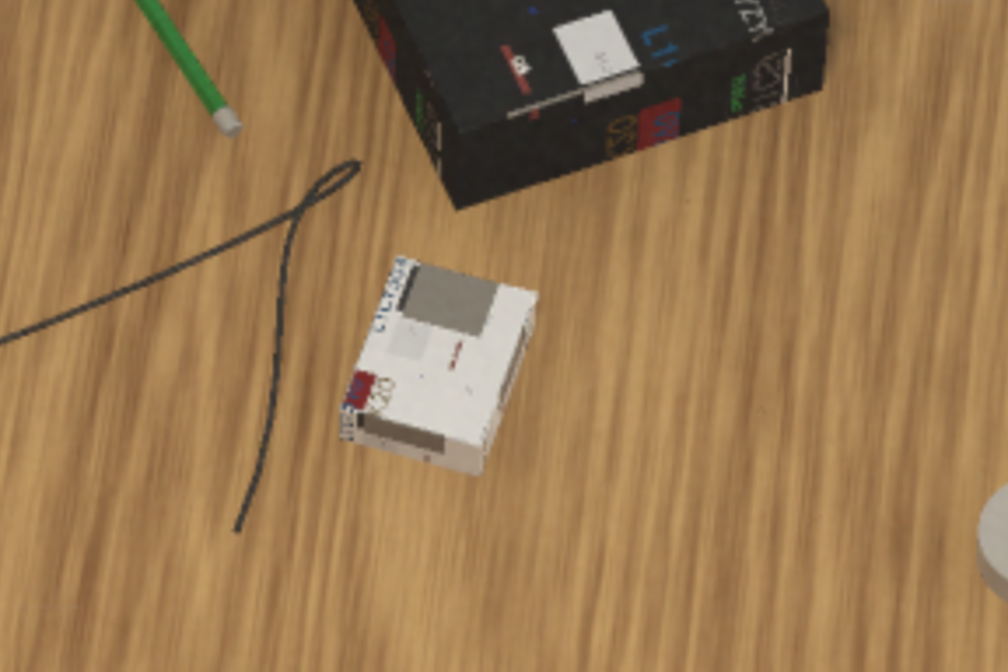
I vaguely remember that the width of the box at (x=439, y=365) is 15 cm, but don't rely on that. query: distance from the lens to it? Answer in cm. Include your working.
Real size ~ 7.1 cm
Opposite edges: (364, 339), (509, 391)
Size in pixels = sqrt((509 - 364)**2 + (391 - 339)**2) = 154 px
Focal length ~ 8680 px
Depth = focal length * real size / size in pixels = 8680 * 7.1 / 154 = 400.2 cm
